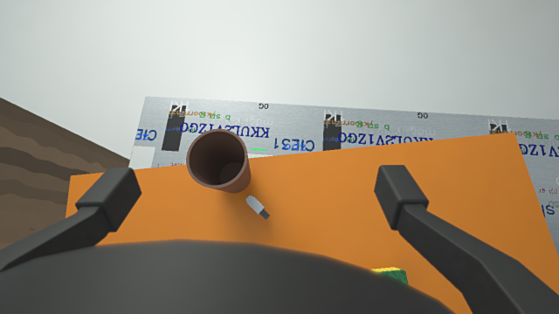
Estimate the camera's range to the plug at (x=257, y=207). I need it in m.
0.368
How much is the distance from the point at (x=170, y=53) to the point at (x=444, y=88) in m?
1.291
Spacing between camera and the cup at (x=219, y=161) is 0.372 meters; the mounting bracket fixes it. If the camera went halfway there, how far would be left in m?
0.186
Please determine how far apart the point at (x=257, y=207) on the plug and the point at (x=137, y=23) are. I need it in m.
1.458
